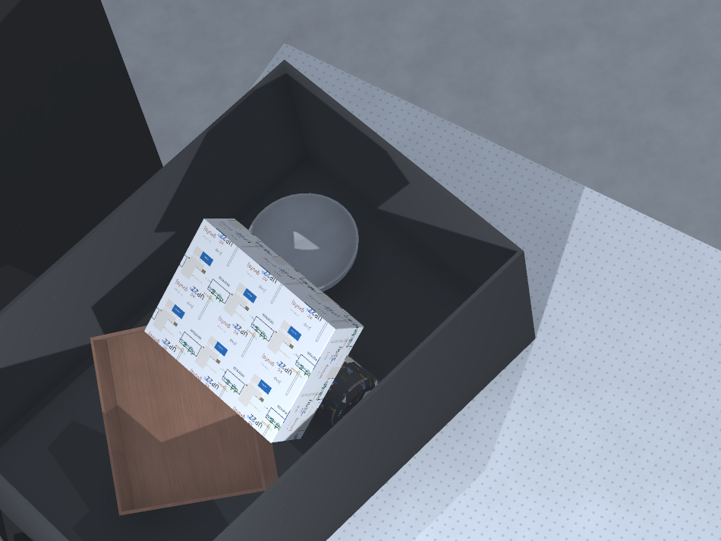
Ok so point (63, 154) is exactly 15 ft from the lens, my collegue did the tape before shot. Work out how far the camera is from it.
15 ft from the camera.
